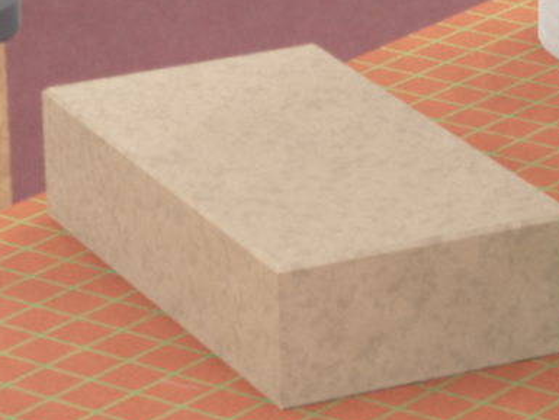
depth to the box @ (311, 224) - 0.623 metres
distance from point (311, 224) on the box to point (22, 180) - 2.838 metres
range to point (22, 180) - 3.453 metres
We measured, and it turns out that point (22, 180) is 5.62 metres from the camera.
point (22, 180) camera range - 5.62 metres
